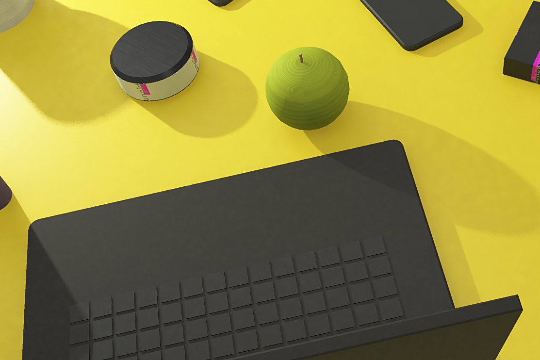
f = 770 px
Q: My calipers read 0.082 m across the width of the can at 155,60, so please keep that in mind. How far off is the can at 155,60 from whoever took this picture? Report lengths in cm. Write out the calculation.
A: Physical size ≈ 8.2 cm (from the question)
Edge pixels: (117, 79), (192, 41)
Size in the image = √((192 - 117)² + (79 - 41)²) = 84 px
Distance = focal length · physical size / size in the image = 770 · 8.2 / 84 = 75.2 cm
